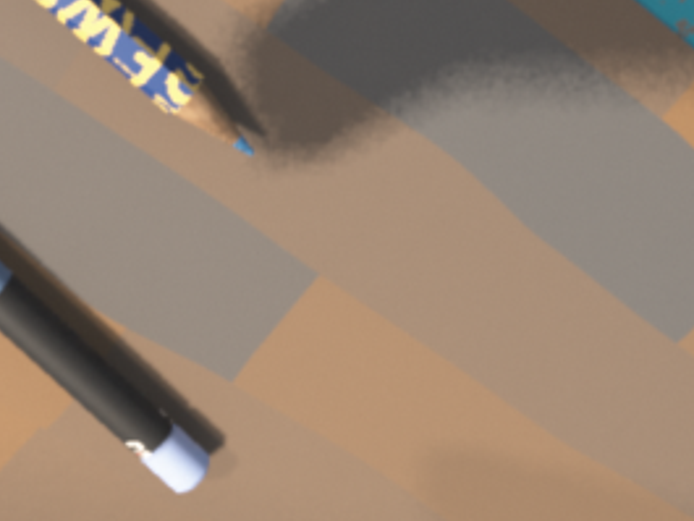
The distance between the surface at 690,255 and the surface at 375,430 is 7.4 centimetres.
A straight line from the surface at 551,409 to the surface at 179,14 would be 11.4 centimetres long.
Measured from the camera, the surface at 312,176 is 25.8 centimetres away.
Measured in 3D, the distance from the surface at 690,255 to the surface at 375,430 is 7.4 centimetres.
